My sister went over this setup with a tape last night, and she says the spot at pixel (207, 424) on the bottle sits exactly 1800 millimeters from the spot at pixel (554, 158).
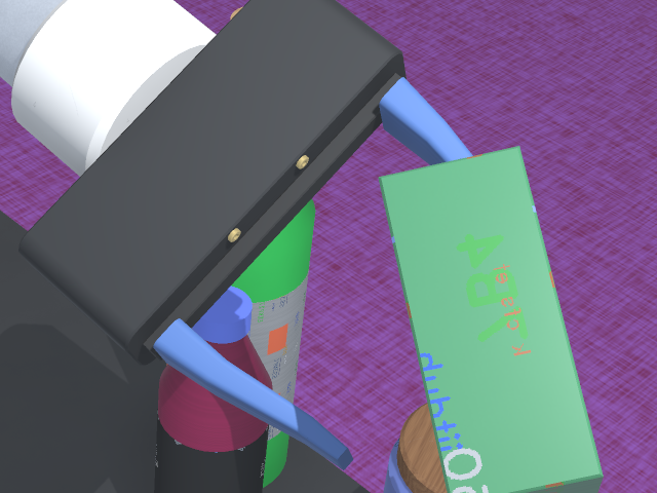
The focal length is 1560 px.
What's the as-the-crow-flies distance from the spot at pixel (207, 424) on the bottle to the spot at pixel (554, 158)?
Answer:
1800 millimeters
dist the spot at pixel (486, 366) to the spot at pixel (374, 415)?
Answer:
1591 millimeters
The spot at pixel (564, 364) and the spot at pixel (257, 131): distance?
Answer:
144 millimeters
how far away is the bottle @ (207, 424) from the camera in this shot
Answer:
729 millimeters
